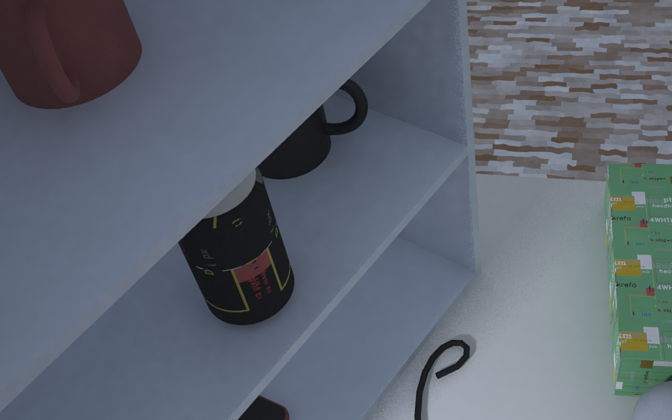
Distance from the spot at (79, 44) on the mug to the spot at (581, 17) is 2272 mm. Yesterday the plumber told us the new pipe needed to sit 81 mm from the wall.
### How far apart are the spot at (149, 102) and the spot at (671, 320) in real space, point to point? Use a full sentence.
The spot at (149, 102) and the spot at (671, 320) are 435 mm apart.

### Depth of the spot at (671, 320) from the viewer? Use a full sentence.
Seen from the camera, the spot at (671, 320) lies at a depth of 654 mm.

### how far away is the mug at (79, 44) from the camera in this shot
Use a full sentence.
Measured from the camera, the mug at (79, 44) is 476 mm away.

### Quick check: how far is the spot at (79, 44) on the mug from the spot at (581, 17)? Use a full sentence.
The vector from the spot at (79, 44) on the mug to the spot at (581, 17) has a length of 2272 mm.

